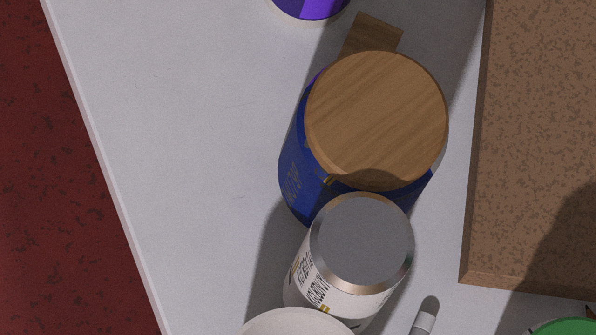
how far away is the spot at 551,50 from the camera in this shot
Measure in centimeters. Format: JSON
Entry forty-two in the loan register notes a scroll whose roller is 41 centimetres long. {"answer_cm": 128}
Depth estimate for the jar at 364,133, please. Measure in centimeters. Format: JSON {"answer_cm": 116.2}
